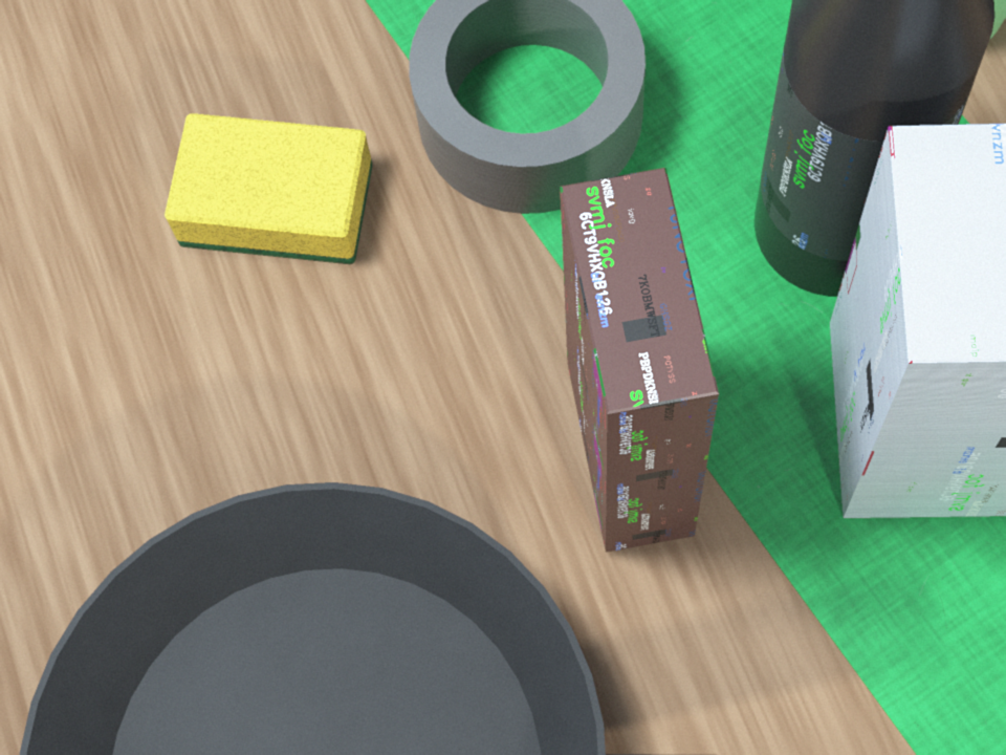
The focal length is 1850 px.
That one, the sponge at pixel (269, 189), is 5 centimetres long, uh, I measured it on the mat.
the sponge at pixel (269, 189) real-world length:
5 centimetres.
